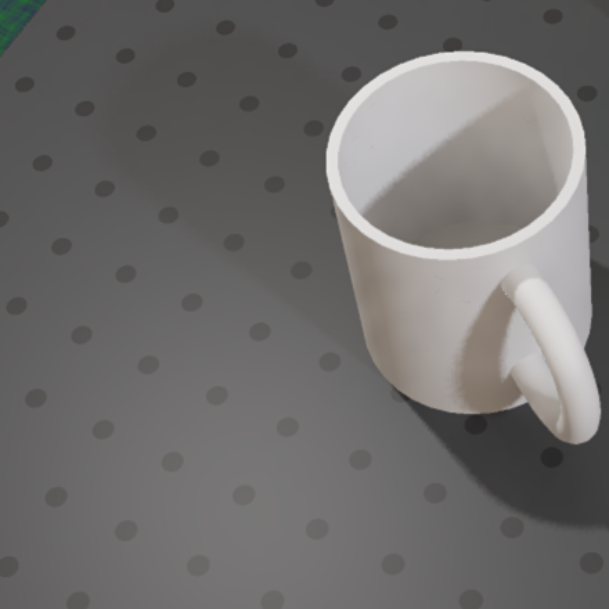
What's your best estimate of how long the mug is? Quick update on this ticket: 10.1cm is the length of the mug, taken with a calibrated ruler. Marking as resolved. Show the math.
Actual span = 10.1 cm, as given
Answer: 10.1 cm
